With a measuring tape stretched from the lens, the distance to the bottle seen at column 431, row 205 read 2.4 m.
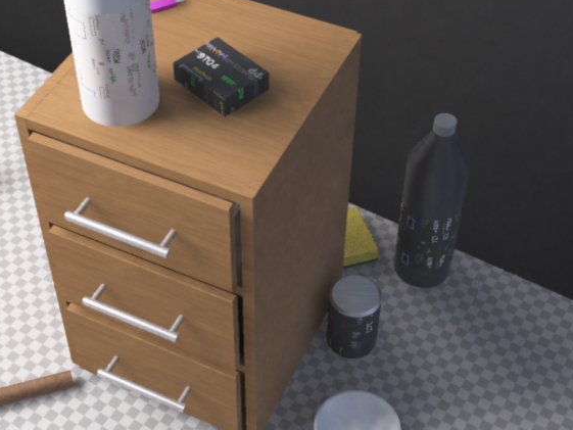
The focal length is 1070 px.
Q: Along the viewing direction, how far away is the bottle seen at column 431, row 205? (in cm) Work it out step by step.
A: Distance from the camera = 240.0 cm (from the question)
Answer: 240.0 cm
